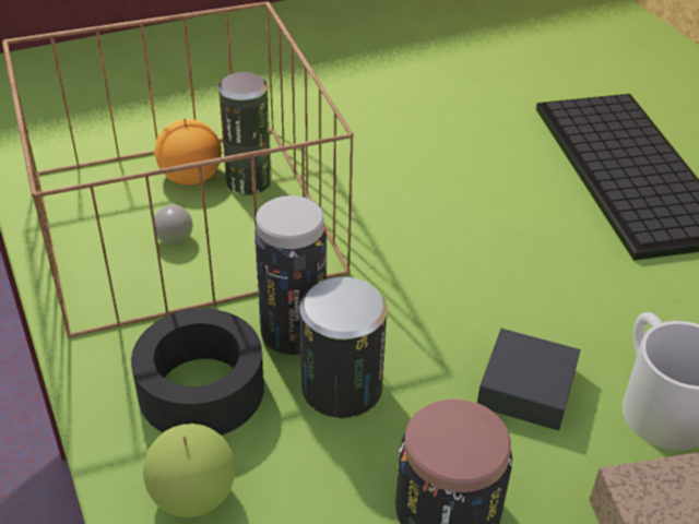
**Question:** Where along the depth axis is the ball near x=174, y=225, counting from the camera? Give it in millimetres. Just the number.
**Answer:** 1002

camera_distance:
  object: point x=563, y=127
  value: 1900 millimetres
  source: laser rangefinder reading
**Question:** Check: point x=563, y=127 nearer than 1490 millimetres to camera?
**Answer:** no

